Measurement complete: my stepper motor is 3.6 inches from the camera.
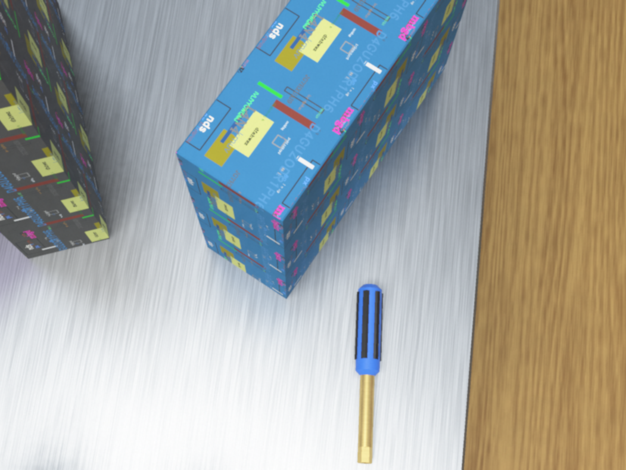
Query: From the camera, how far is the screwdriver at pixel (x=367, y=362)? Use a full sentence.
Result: Along the camera's viewing axis, the screwdriver at pixel (x=367, y=362) is 24.4 inches out.
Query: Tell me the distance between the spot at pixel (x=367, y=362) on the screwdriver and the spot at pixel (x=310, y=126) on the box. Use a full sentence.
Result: Between the spot at pixel (x=367, y=362) on the screwdriver and the spot at pixel (x=310, y=126) on the box, the distance is 7.6 inches.
